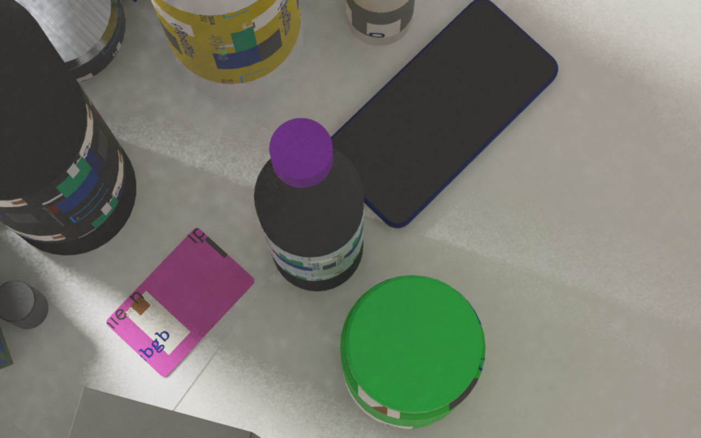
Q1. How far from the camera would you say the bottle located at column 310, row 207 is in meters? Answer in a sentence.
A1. The bottle located at column 310, row 207 sits about 0.636 metres away.

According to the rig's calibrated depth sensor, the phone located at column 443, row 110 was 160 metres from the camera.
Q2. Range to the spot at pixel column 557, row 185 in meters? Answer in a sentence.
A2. It's about 0.82 metres away.

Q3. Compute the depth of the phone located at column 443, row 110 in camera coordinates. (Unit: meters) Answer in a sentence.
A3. 160 metres can't be right. It looks like about 0.823 metres.

